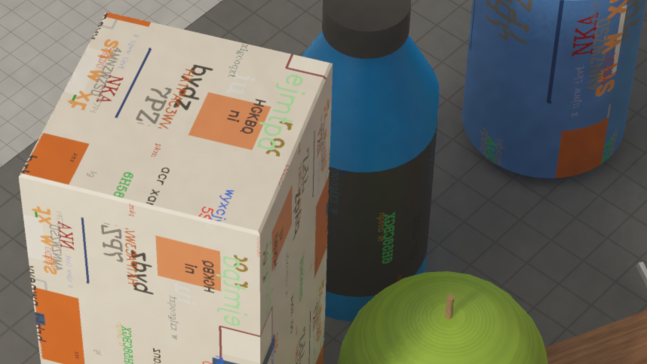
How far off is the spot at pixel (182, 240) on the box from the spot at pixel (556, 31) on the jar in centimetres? 24.1cm
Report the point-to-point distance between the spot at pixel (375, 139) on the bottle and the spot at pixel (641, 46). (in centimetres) 21.3cm
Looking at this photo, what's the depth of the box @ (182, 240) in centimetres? 65.8cm
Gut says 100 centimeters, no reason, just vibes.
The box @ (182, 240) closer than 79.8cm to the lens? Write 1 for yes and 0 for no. 1
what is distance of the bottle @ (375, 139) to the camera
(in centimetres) 79.5cm
